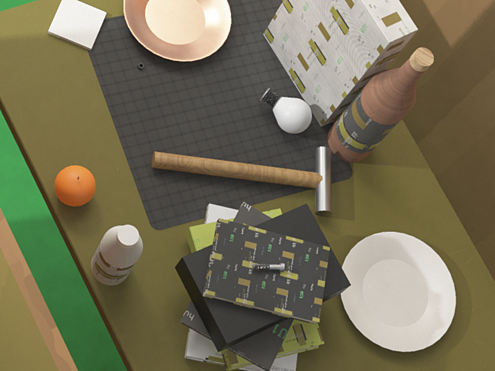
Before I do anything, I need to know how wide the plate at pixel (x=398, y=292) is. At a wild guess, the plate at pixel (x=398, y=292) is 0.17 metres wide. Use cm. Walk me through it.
Distance ≈ 186.4 cm
Edges: (353, 247), (441, 335)
Span in pixels = √((441 − 353)² + (335 − 247)²) = 124 px
Focal length ≈ 1190 px
Real span = distance × span in pixels ÷ focal length = 186.4 × 124 ÷ 1190 = 19.4 cm
